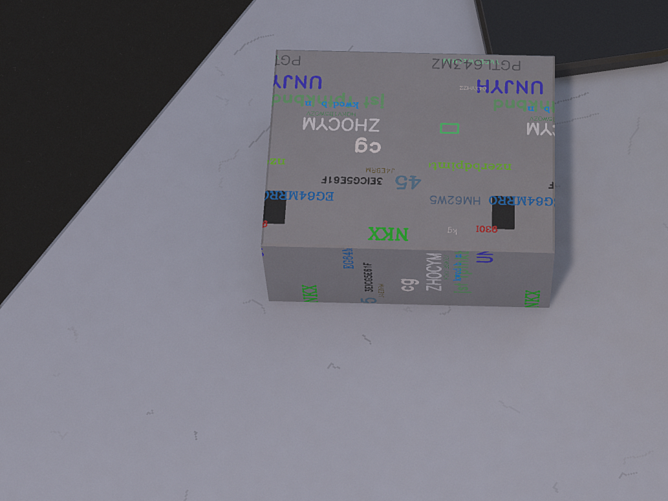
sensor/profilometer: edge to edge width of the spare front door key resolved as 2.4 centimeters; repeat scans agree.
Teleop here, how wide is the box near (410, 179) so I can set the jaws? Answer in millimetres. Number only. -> 102
